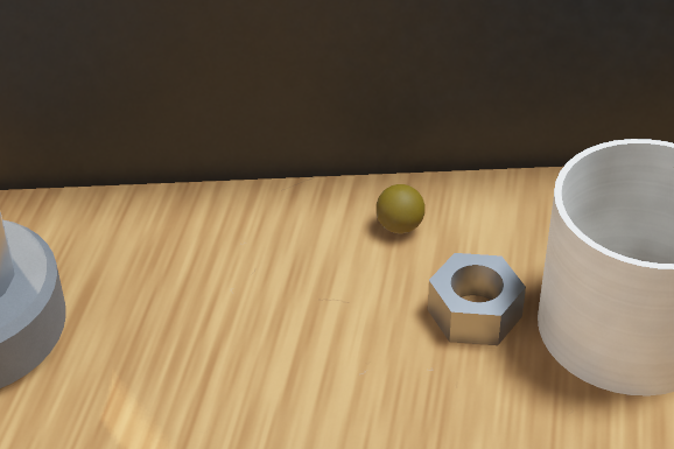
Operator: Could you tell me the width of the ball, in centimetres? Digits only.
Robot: 2.4
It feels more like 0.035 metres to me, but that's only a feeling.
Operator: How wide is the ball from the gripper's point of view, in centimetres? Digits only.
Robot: 2.4
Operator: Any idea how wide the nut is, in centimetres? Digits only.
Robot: 4.4
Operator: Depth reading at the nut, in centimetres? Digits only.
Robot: 58.9
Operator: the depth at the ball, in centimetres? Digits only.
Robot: 61.2
